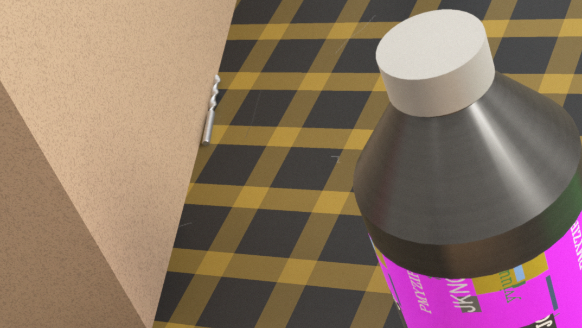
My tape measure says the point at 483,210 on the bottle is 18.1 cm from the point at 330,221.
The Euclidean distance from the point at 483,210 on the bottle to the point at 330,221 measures 18.1 cm.
